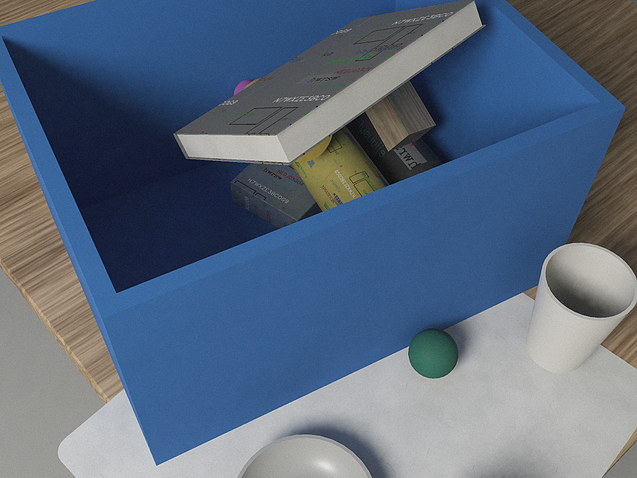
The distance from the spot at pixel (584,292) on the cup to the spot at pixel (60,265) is 0.484 meters.
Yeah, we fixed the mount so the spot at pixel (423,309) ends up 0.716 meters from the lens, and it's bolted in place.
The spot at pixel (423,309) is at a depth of 0.716 meters.
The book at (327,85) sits 0.618 meters from the camera.
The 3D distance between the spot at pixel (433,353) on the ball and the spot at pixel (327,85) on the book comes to 0.262 meters.
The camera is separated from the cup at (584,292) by 0.736 meters.
